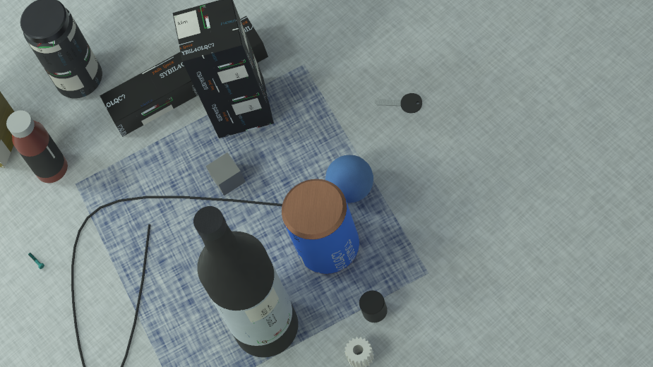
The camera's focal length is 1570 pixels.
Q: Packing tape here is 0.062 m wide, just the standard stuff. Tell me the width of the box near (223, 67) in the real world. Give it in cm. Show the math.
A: Distance ≈ 181.3 cm
Opposite edges: (191, 80), (254, 56)
Span in pixels = sqrt((254 - 191)^2 + (80 - 56)^2) = 67 px
Physical span = distance * span in pixels / focal length = 181.3 * 67 / 1570 = 7.7 cm
